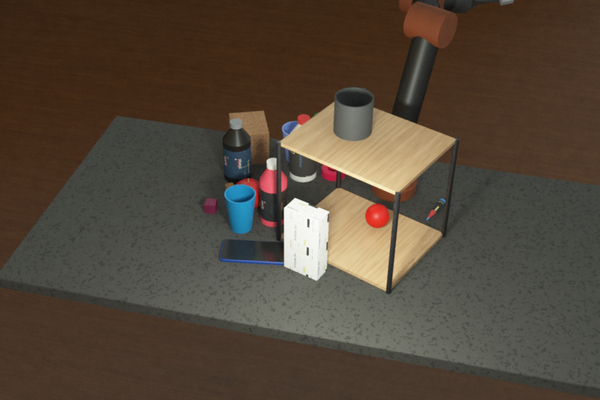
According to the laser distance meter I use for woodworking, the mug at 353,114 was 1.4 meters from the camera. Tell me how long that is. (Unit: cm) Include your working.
Distance = 140.0 cm (given)
Edge pixels: (352, 140), (354, 87)
Size in pixels = √((354 - 352)² + (140 - 87)²) = 53 px
Focal length ≈ 920 px
Actual size = distance × size in pixels / focal length = 140.0 × 53 / 920 = 8.1 cm
